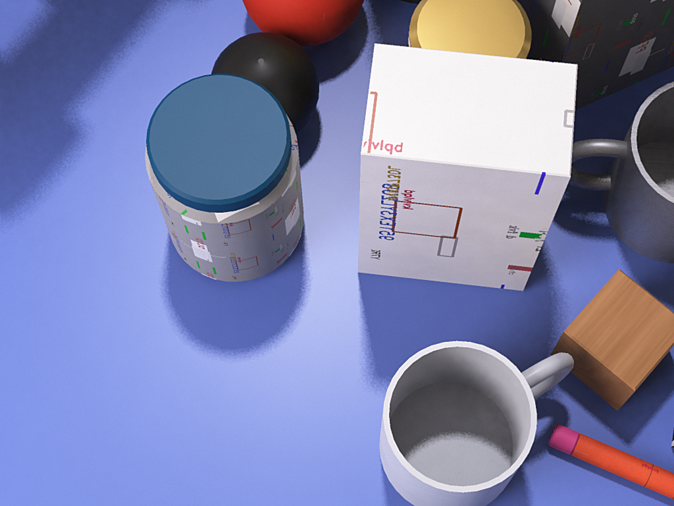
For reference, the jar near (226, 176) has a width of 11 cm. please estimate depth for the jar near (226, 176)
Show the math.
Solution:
True size = 11.0 cm (given)
Opposite edges: (157, 200), (298, 153)
Size in pixels = √((298 − 157)² + (200 − 153)²) = 149 px
Focal length ≈ 1260 px
Depth = focal length × true size / size in pixels = 1260 × 11.0 / 149 = 93.0 cm
